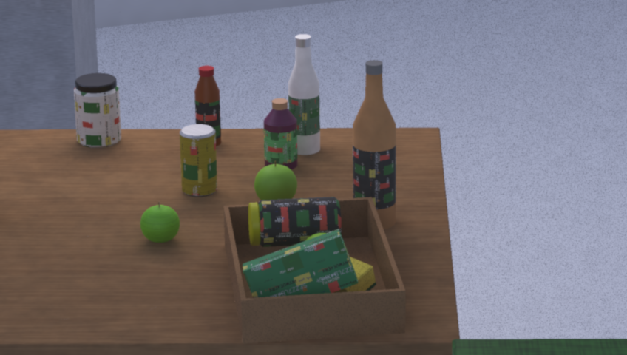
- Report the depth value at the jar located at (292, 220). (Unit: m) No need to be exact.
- 3.4m
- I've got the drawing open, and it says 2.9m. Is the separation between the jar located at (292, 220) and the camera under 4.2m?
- yes
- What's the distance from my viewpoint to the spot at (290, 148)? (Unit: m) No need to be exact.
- 3.3m
